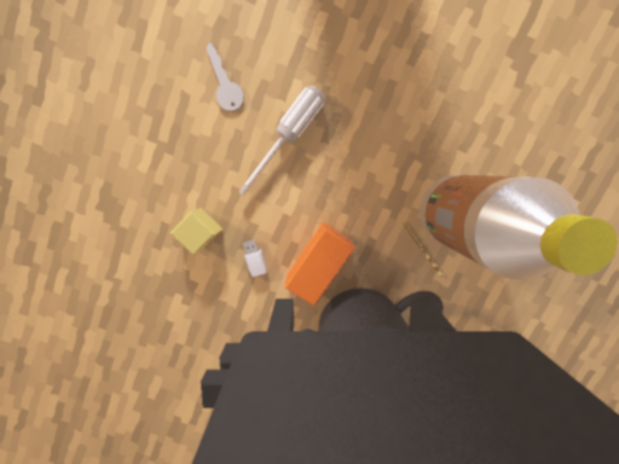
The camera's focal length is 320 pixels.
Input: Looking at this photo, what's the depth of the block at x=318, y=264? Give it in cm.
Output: 27.8cm
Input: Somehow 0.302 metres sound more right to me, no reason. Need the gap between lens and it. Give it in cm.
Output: 27.8cm
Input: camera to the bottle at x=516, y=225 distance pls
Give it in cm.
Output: 18.7cm
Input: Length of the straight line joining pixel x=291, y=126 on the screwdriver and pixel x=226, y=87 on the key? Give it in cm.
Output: 7cm
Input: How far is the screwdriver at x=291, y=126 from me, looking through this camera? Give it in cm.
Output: 27.4cm
